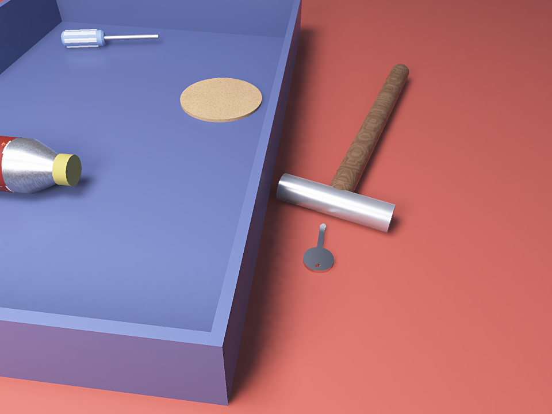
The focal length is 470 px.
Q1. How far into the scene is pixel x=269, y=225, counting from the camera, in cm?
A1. 44.3 cm.

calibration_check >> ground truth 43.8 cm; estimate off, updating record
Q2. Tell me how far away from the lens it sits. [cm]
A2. 43.8 cm.

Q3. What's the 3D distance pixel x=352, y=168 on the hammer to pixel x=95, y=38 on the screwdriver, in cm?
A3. 45.2 cm.

